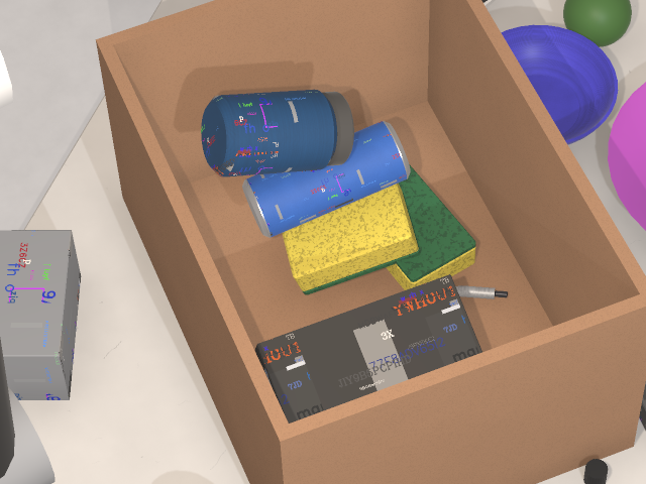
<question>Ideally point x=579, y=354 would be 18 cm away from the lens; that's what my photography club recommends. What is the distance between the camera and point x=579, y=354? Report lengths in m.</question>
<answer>The camera sees point x=579, y=354 at a depth of 1.67 m.</answer>
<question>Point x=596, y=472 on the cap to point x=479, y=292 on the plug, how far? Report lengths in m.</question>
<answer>Taking depth into account, point x=596, y=472 on the cap and point x=479, y=292 on the plug are 0.2 m apart.</answer>
